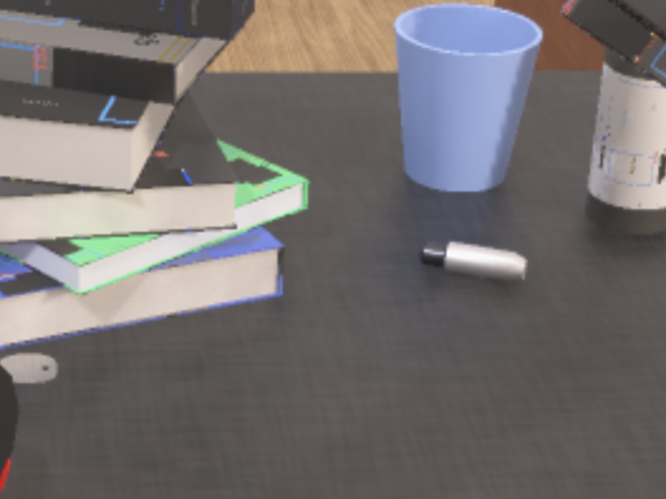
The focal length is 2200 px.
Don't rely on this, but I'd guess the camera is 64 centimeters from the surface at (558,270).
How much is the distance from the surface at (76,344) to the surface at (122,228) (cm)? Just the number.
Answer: 6.1
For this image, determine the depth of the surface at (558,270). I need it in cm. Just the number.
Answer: 116.1
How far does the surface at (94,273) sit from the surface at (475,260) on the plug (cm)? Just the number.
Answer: 20.9
